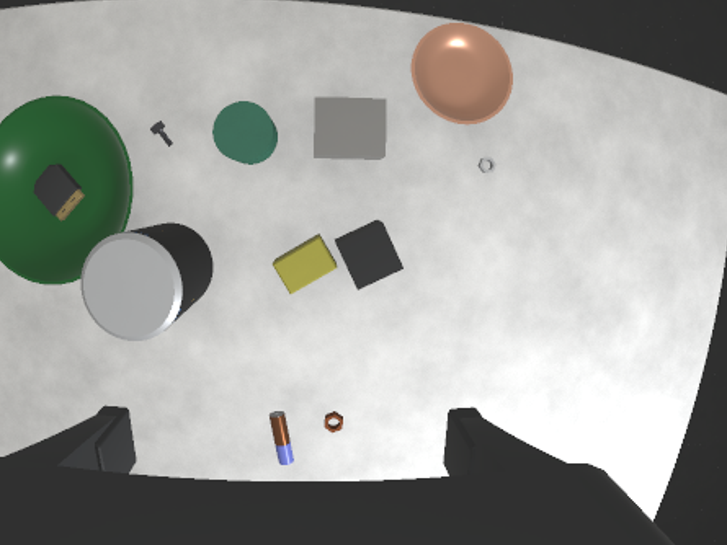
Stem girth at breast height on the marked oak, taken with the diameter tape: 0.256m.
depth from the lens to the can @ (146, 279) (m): 0.308
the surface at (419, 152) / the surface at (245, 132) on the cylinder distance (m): 0.146
